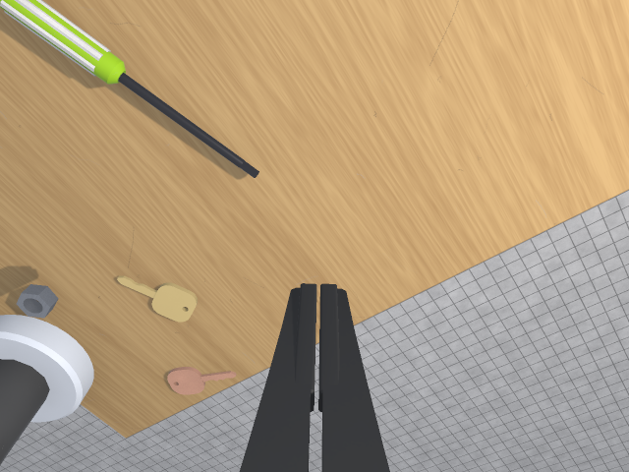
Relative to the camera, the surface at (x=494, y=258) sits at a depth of 1.32 meters.
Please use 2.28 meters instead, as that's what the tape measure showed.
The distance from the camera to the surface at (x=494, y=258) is 2.28 meters.
